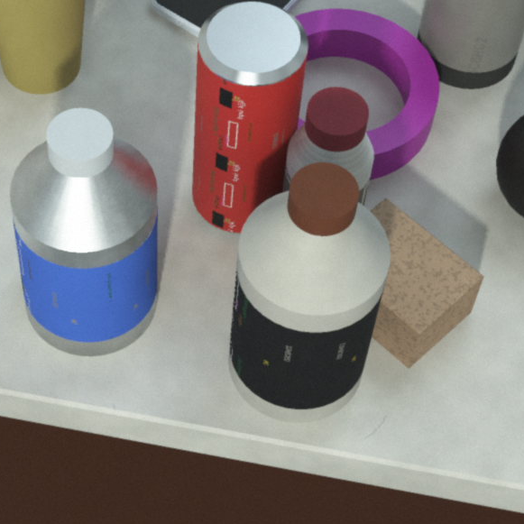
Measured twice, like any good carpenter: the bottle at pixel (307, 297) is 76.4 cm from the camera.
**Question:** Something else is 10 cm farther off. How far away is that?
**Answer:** 86.4 cm.

